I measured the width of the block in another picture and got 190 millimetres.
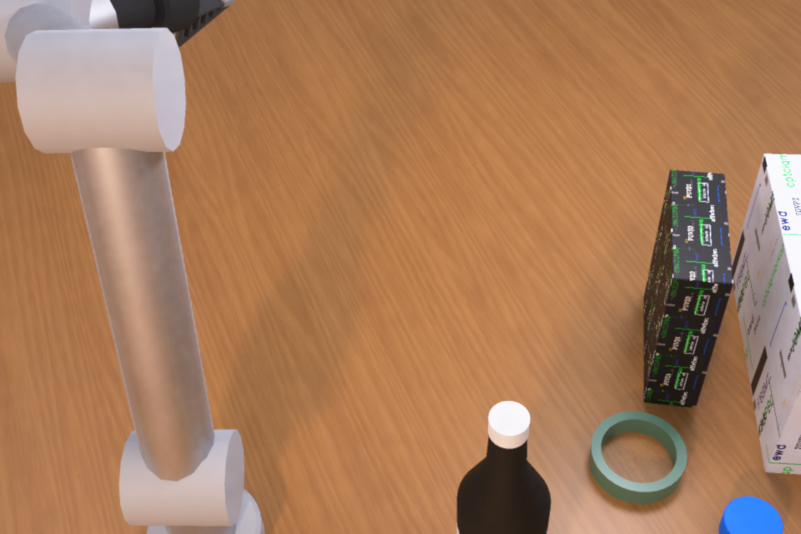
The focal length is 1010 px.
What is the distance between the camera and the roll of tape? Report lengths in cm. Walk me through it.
True span ~ 9.5 cm
Edge pixels: (591, 446), (685, 469)
Span in the image = sqrt((685 - 591)**2 + (469 - 446)**2) = 97 px
Distance = focal length * true span / span in the image = 1010 * 9.5 / 97 = 98.9 cm
